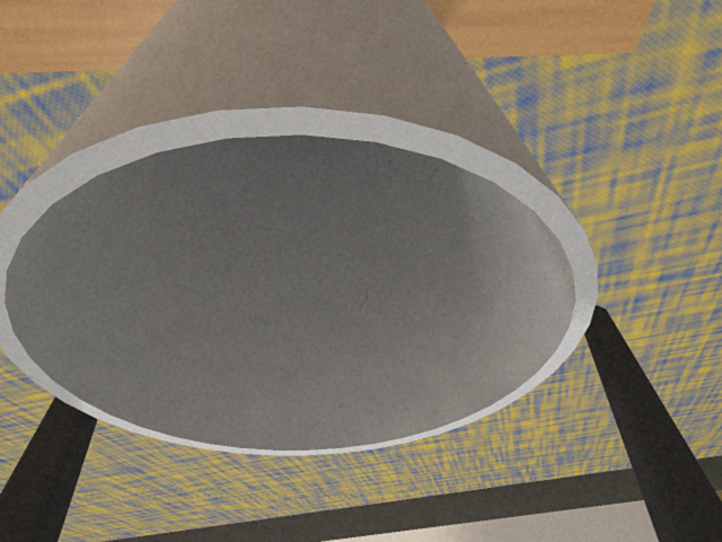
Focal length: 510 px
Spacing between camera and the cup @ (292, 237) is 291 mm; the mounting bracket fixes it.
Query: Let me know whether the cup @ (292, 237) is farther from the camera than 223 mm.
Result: Yes.
